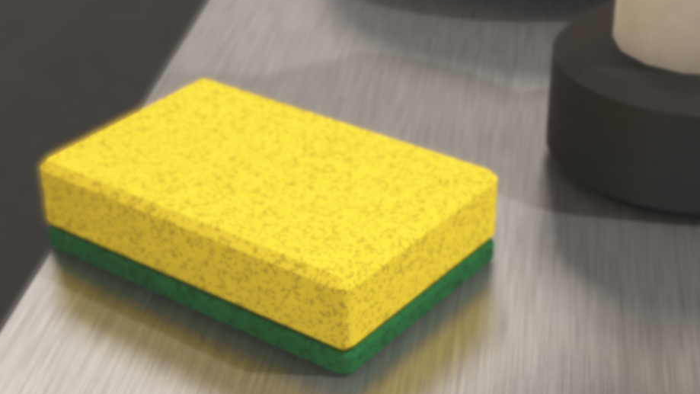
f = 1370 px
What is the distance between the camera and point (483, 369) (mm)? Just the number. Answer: 301
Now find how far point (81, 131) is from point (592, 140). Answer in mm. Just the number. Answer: 1792
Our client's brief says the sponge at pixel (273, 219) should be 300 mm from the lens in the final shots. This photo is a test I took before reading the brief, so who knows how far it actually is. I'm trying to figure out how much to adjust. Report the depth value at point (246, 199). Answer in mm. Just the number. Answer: 318
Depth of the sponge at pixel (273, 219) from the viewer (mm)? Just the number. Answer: 310
